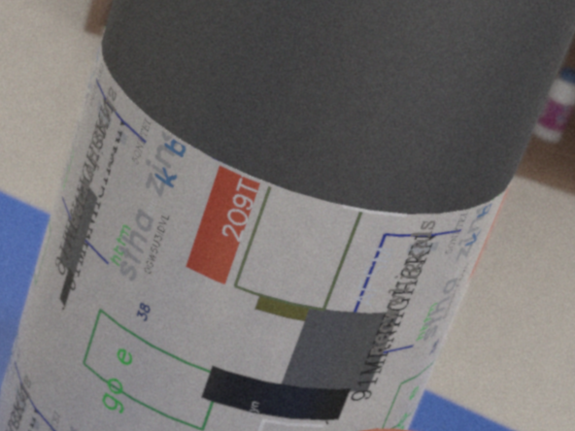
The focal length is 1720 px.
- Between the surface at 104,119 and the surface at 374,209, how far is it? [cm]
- 5.6 centimeters
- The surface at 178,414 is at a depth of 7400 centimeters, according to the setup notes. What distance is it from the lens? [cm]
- That 7400 centimeters doesn't fit this picture. I'd estimate 33.5 centimeters.
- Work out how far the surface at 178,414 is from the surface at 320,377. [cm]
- 2.9 centimeters
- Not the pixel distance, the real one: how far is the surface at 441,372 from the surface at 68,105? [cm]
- 59.9 centimeters
